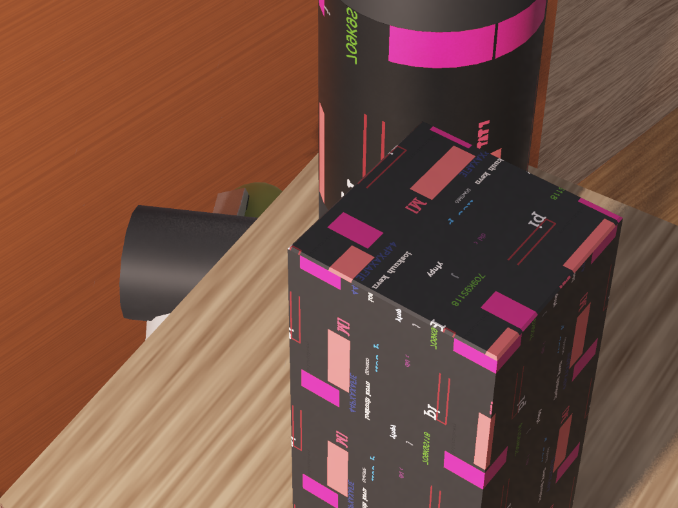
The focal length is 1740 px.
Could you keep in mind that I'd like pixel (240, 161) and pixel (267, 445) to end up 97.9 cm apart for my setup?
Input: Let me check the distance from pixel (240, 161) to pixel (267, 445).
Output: approximately 94.2 cm
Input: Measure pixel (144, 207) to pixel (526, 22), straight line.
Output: approximately 56.7 cm
